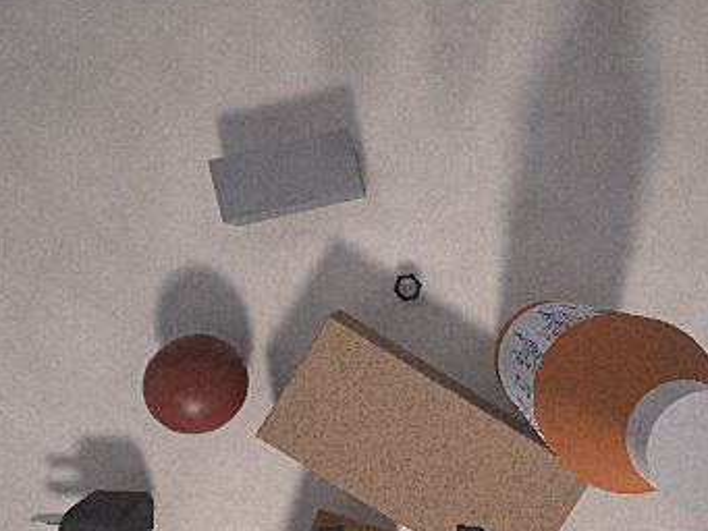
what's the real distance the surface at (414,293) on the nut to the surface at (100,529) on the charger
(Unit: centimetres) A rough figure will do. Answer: 18 centimetres
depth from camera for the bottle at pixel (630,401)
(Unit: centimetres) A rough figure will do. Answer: 14 centimetres
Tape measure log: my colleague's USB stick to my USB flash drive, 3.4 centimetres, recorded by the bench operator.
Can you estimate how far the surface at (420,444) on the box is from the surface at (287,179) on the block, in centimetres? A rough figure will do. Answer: 14 centimetres
